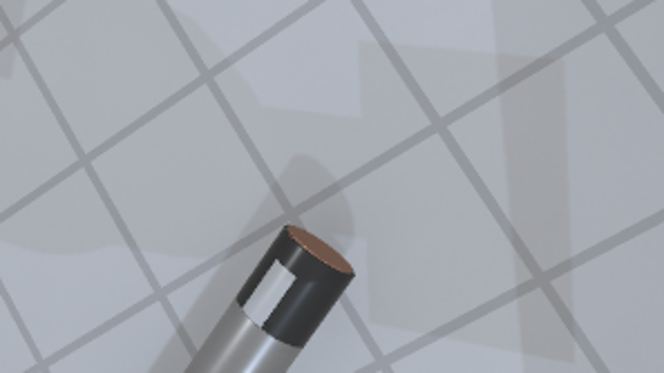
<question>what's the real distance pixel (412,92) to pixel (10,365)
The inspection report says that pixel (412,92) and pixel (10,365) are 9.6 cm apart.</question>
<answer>9.6 cm</answer>
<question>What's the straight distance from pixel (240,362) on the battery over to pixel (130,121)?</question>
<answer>5 cm</answer>
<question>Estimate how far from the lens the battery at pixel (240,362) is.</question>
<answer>12 cm</answer>
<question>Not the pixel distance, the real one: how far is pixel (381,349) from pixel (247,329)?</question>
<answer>2.5 cm</answer>
